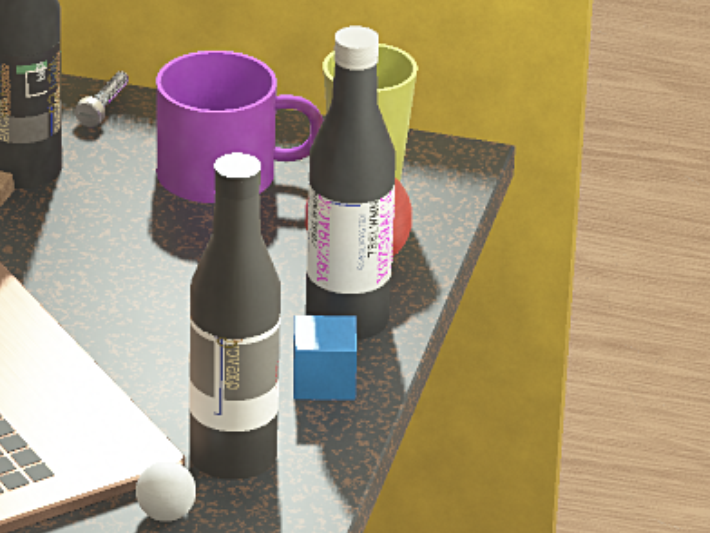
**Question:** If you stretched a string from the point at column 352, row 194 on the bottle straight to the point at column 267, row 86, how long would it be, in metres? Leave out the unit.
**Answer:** 0.25

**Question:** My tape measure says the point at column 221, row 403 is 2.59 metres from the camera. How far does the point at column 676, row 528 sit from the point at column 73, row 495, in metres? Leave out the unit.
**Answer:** 1.44

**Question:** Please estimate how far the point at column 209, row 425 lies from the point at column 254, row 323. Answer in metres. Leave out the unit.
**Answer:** 0.08

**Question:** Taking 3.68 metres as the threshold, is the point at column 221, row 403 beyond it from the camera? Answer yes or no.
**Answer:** no

